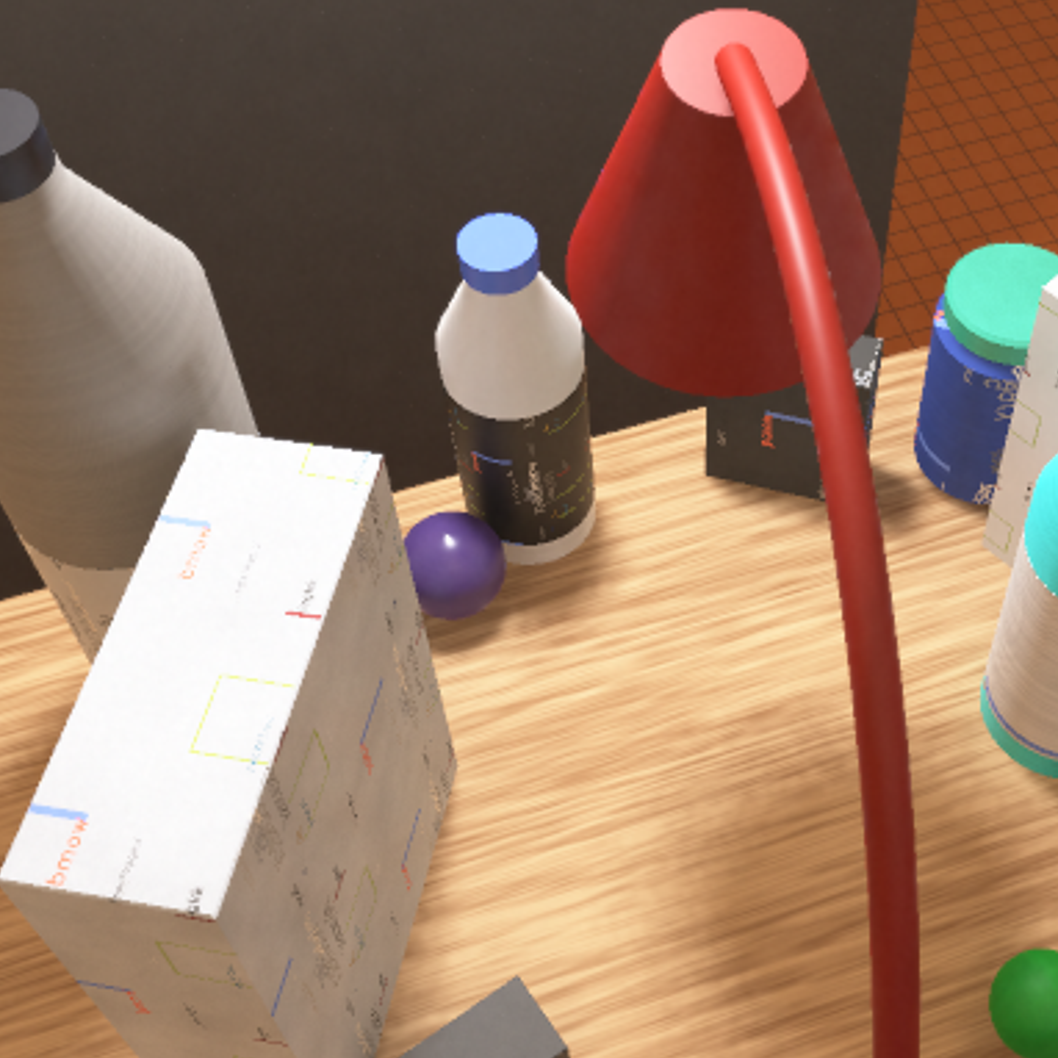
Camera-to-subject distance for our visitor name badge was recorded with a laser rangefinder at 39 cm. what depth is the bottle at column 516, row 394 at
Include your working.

Physical size ≈ 5.6 cm
Edges: (446, 401), (585, 376)
Apparent size = √((585 − 446)² + (401 − 376)²) = 141 px
Focal length ≈ 1690 px
Distance = focal length × physical size ÷ apparent size = 1690 × 5.6 ÷ 141 = 67.1 cm
